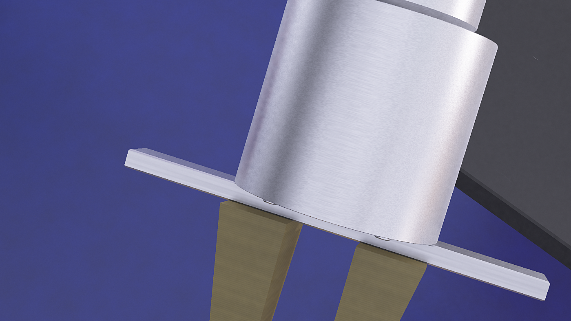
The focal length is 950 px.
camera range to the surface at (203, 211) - 1788mm
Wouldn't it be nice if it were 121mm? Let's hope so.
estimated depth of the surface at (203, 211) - 1788mm
